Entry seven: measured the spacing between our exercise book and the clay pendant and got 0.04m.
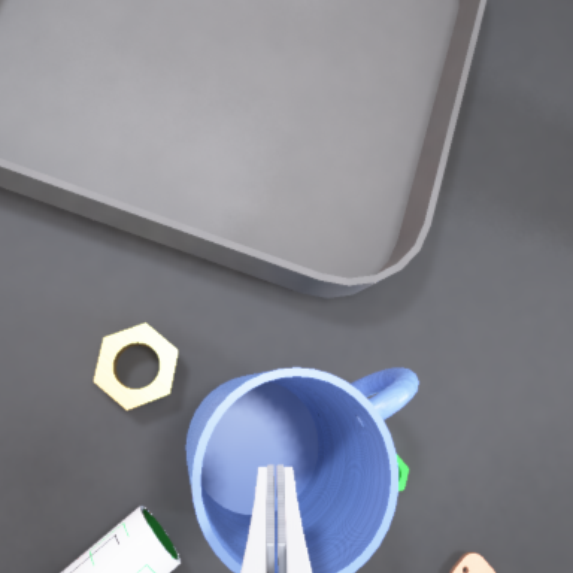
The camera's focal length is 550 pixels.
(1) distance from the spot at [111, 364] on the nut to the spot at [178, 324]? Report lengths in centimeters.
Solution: Roughly 4.5 centimeters.
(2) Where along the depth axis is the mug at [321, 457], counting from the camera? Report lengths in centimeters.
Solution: Roughly 30.5 centimeters.
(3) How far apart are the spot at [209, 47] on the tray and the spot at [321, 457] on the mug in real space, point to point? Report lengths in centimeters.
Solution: Roughly 25.8 centimeters.
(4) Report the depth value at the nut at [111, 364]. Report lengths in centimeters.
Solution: Roughly 28.4 centimeters.
